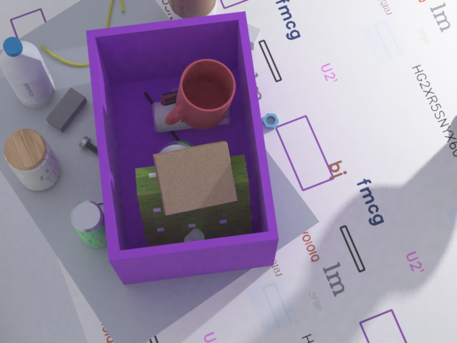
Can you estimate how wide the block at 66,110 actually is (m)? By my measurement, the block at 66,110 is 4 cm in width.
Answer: 0.04 meters
